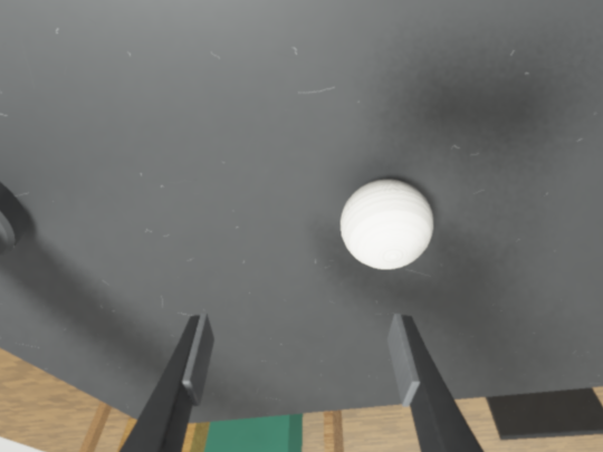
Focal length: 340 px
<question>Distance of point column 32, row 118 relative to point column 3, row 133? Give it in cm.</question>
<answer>approx. 2.6 cm</answer>
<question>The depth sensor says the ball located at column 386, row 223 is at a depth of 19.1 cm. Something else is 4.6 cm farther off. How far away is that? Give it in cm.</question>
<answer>23.7 cm</answer>
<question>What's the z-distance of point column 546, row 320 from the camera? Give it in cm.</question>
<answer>approx. 33.7 cm</answer>
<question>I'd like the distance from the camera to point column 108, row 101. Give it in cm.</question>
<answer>approx. 19.9 cm</answer>
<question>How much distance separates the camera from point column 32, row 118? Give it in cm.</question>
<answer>approx. 20.7 cm</answer>
